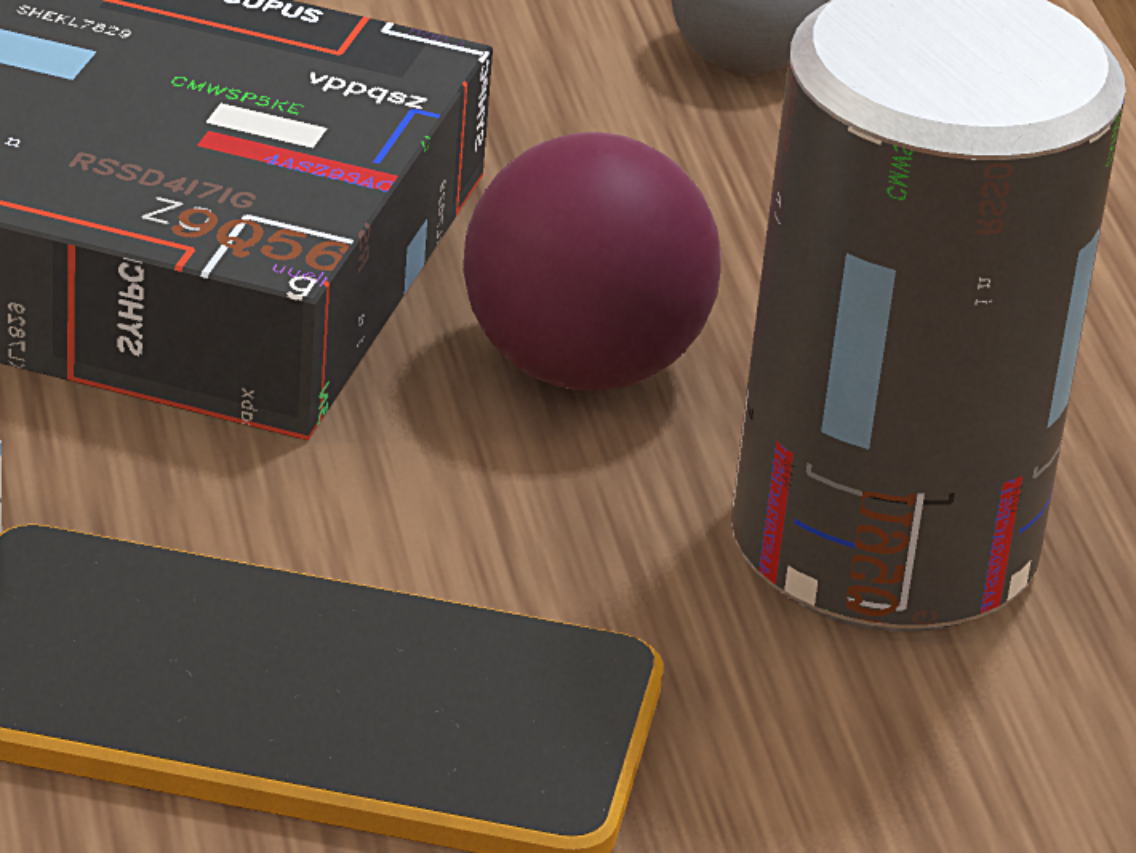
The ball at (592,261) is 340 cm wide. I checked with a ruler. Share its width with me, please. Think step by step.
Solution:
340 cm can't be right, so I'll go by the picture.
Depth ≈ 89.1 cm
Edges: (478, 205), (707, 319)
Size in the image = √((707 − 478)² + (319 − 205)²) = 256 px
Focal length ≈ 4110 px
Real size = depth × size in the image / focal length = 89.1 × 256 / 4110 = 5.5 cm
